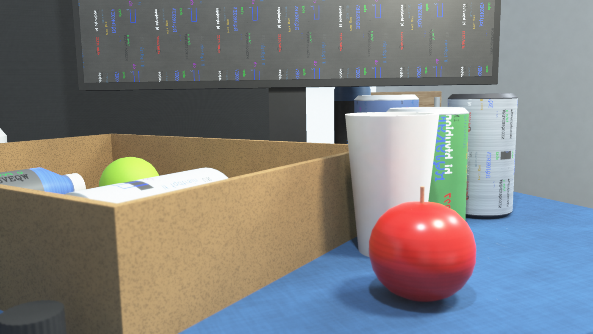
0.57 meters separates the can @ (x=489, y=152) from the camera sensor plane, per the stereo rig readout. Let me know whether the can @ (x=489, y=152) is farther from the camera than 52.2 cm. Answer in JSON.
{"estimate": true}
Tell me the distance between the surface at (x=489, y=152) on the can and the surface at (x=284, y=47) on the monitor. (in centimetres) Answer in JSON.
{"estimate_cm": 41.5}
